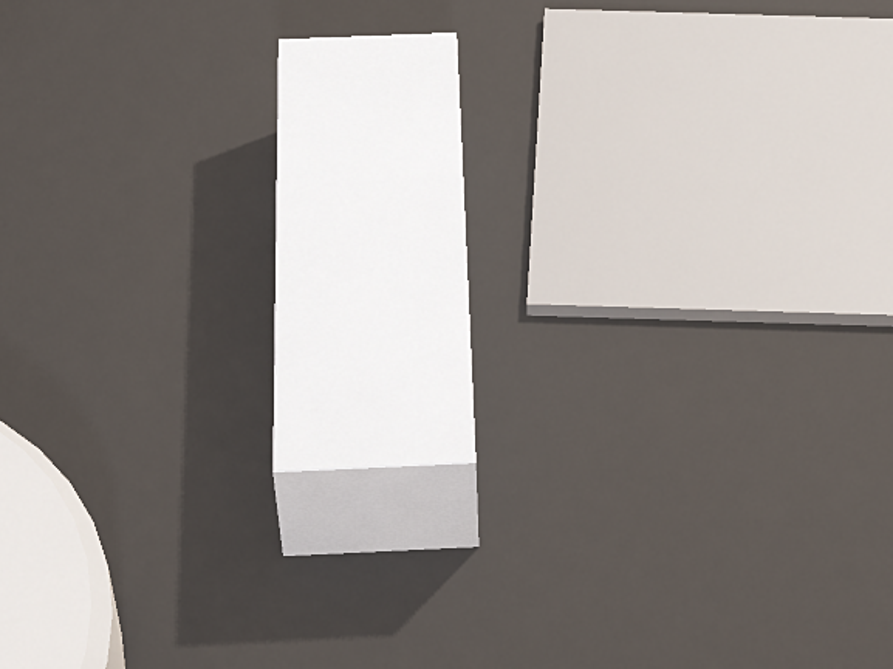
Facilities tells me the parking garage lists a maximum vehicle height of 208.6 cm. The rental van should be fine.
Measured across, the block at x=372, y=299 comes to 4.5 cm.
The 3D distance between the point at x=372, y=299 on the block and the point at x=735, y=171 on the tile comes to 11.5 cm.
